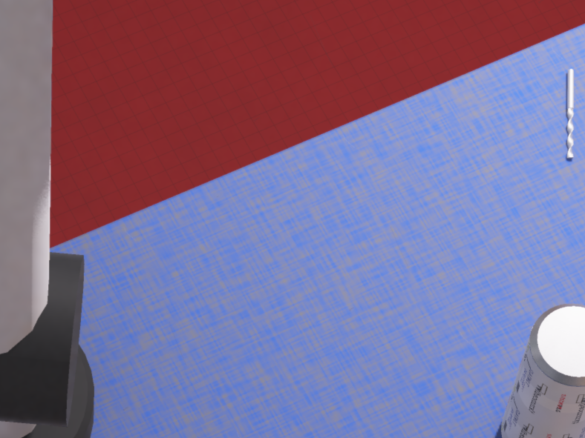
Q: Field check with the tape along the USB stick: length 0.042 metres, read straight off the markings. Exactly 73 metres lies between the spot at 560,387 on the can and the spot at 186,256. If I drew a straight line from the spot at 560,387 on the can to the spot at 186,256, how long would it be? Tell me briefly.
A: I think there's been a mix-up: it looks like 0.28 metres, not 73 metres.
